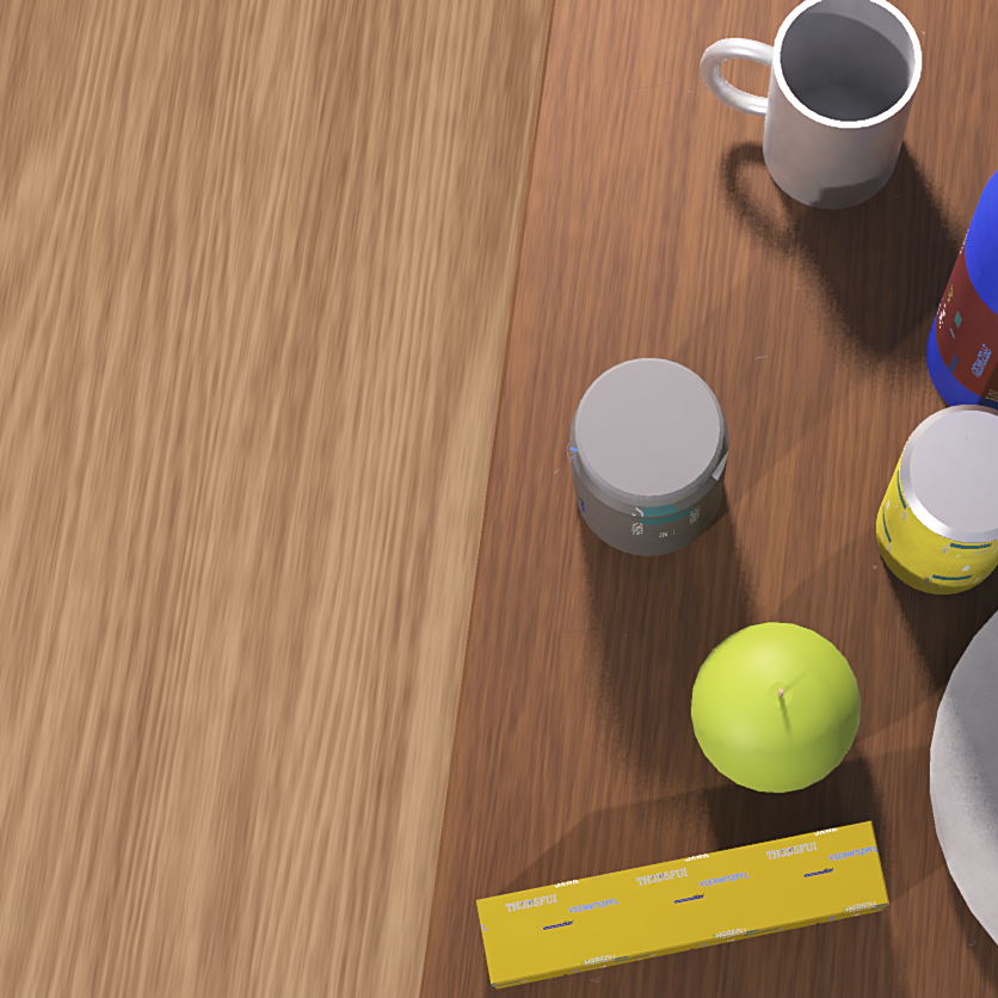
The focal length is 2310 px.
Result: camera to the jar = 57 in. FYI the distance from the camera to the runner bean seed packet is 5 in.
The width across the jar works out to 4 in.
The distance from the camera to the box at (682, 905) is 58 in.
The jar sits 57 in from the camera.
